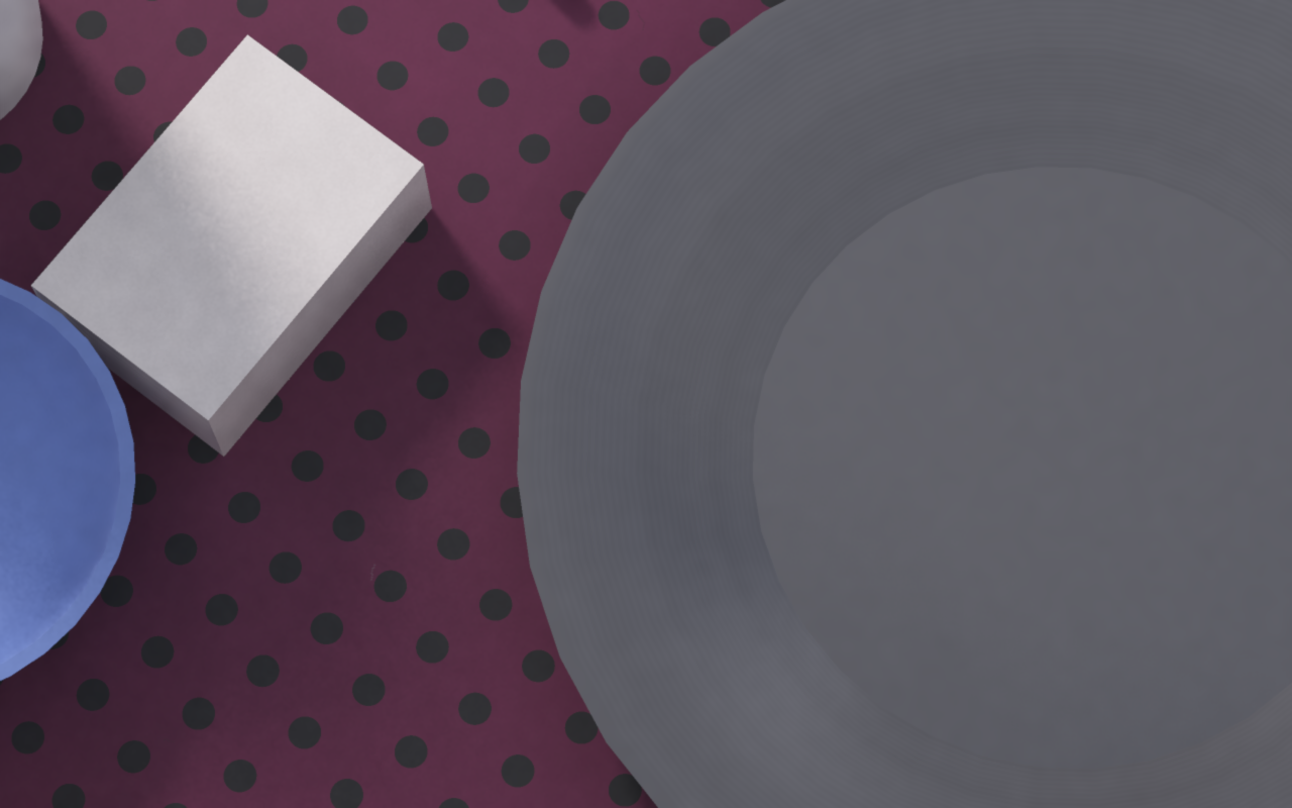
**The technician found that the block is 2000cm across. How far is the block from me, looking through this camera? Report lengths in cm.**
~74.6cm.

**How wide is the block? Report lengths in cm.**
2000cm can't be right. It looks like about 7.1cm.

